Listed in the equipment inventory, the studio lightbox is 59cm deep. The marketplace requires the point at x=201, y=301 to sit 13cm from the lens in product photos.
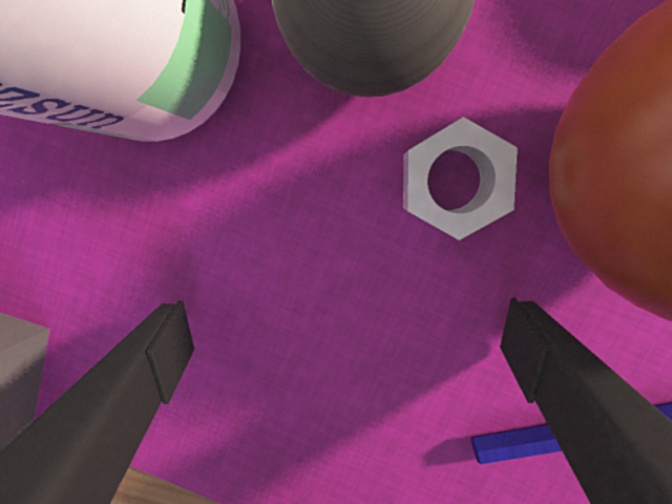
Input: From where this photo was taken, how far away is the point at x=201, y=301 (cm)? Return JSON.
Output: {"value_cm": 12}
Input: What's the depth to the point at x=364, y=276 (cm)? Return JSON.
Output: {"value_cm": 12}
